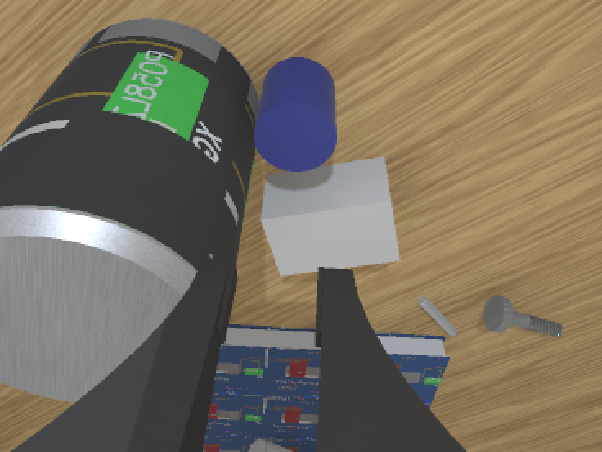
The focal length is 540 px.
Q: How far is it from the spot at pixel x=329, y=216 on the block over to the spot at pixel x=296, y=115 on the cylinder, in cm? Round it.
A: 5 centimetres
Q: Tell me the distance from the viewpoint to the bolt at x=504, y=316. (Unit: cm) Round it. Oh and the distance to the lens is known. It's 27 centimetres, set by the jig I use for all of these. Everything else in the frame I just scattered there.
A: 27 centimetres
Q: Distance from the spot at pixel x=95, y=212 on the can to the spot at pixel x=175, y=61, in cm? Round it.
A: 7 centimetres
